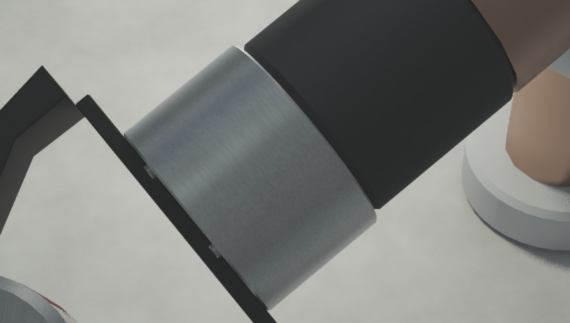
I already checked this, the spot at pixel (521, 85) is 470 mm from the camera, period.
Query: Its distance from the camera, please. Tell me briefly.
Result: Depth: 470 mm.
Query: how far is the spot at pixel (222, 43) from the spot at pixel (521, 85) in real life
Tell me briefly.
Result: 568 mm
